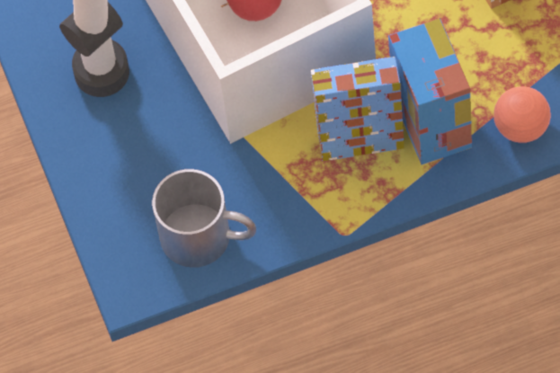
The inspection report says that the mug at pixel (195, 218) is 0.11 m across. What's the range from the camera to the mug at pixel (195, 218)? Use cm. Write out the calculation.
Real span = 11.0 cm (given)
Endpoints: (160, 183), (223, 252)
Span in pixels = sqrt((223 - 160)**2 + (252 - 183)**2) = 93 px
Focal length ~ 3470 px
Depth = focal length * real span / span in pixels = 3470 * 11.0 / 93 = 410.4 cm
